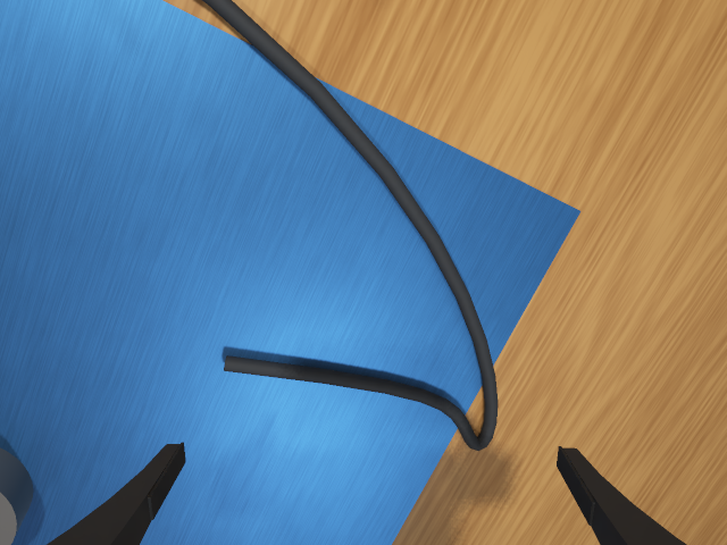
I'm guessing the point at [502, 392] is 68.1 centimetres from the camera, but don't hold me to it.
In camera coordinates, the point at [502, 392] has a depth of 27.2 centimetres.
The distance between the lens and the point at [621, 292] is 26.7 centimetres.
